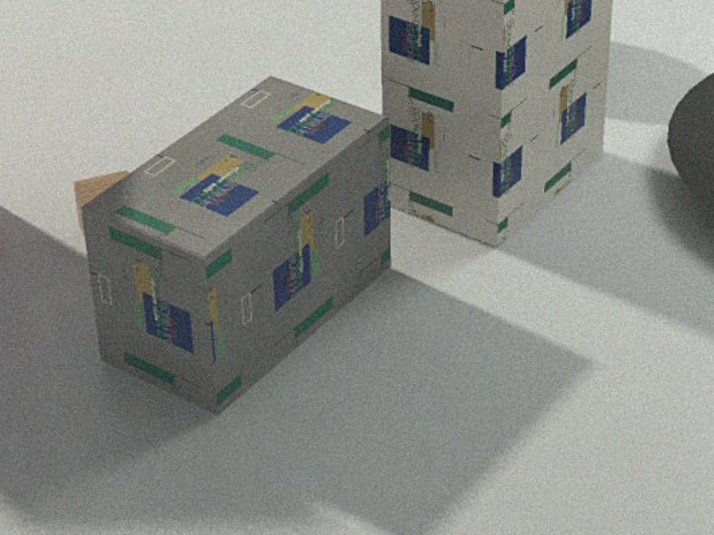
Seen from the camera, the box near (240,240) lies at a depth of 70.5 centimeters.
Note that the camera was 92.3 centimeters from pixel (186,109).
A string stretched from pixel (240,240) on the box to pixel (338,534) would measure 11.7 centimeters.
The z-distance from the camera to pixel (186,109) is 92.3 centimeters.
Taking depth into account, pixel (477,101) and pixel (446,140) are 3 centimeters apart.
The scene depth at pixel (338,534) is 68.1 centimeters.
